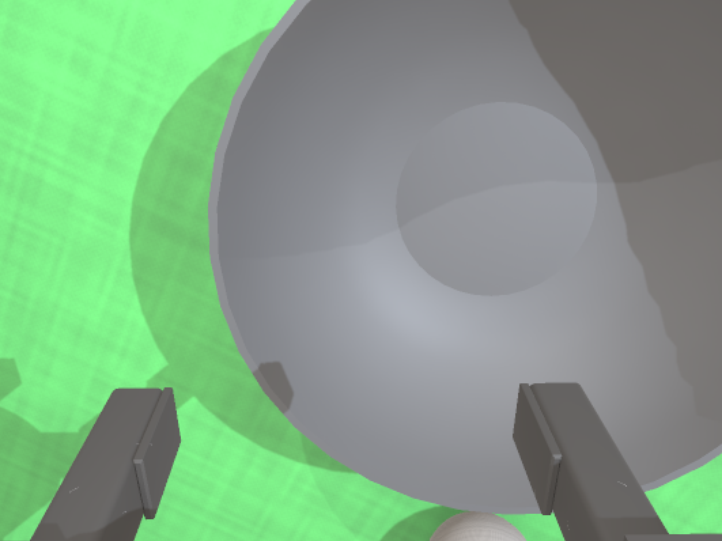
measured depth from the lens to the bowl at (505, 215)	0.262 m.
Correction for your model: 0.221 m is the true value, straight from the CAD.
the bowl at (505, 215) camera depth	0.221 m.
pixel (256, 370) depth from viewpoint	0.182 m.
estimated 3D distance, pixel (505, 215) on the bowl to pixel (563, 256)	0.026 m.
